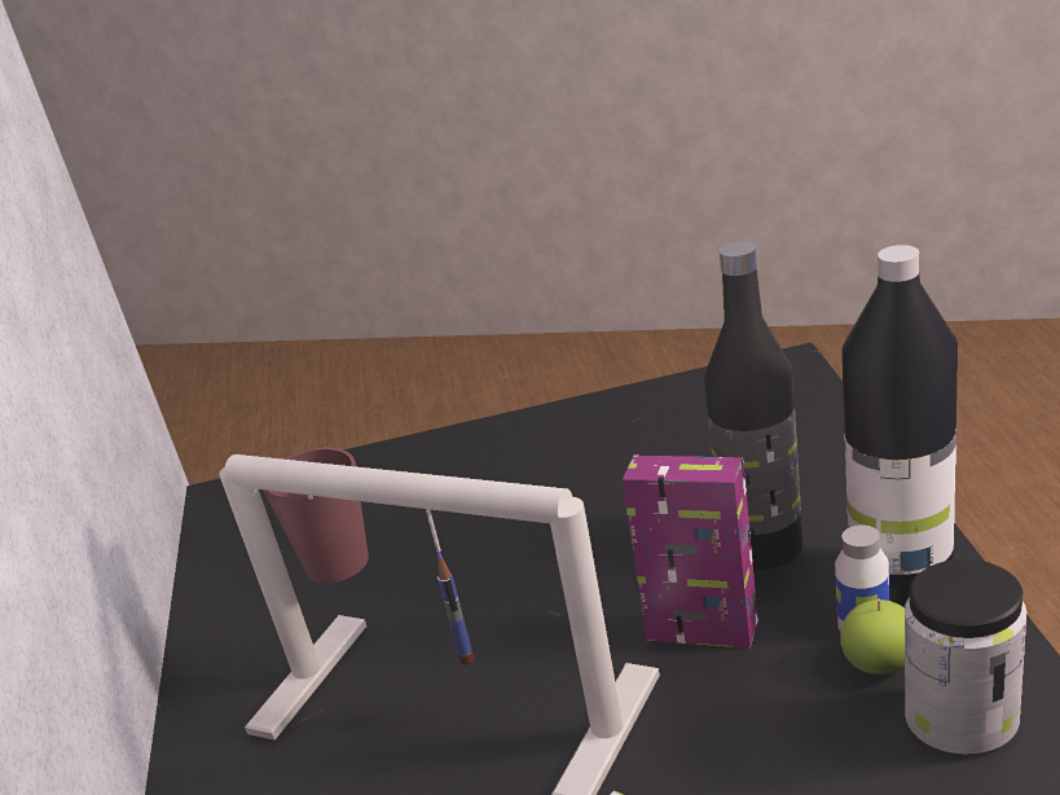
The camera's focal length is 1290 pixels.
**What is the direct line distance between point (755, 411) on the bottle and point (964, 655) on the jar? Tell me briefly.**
Roughly 296 mm in a straight line.

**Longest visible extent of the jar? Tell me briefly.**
Roughly 144 mm at its longest.

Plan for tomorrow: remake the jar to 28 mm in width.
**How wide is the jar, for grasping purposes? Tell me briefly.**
Maybe 81 mm.

